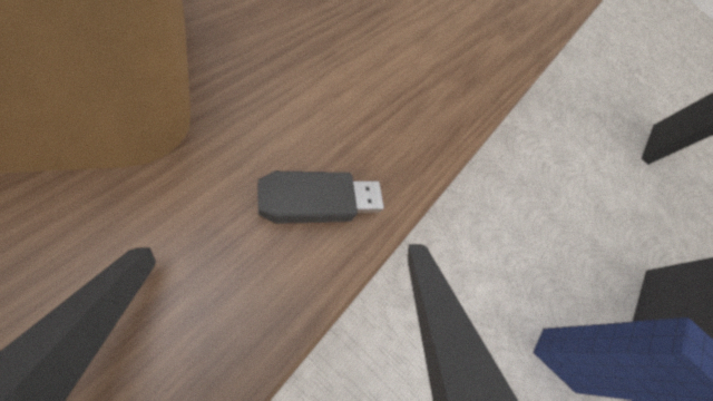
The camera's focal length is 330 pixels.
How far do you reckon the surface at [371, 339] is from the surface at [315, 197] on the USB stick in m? 0.902
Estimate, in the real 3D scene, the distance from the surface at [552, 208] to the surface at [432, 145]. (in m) 1.424
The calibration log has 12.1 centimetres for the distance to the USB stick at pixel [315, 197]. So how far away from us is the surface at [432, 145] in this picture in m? 0.162
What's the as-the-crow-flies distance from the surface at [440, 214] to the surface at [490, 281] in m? 0.281
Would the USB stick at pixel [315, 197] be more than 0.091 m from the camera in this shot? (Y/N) Y
